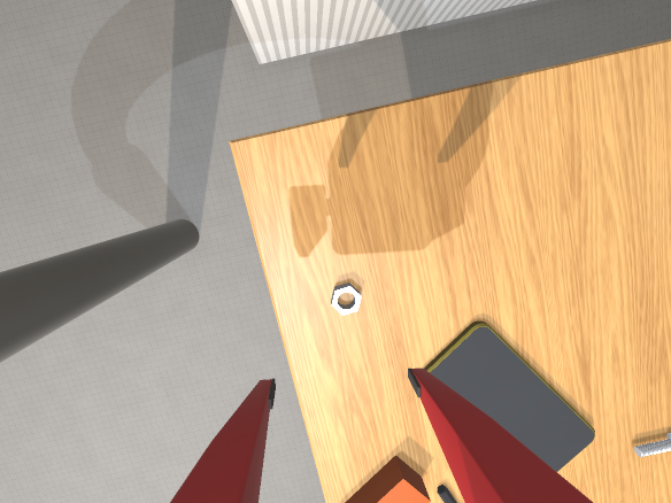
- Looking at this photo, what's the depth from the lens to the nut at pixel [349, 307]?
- Approx. 0.265 metres.
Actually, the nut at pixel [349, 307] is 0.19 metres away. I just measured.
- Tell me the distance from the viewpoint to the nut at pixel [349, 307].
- 0.19 metres.
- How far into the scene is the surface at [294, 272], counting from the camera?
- Approx. 0.19 metres.
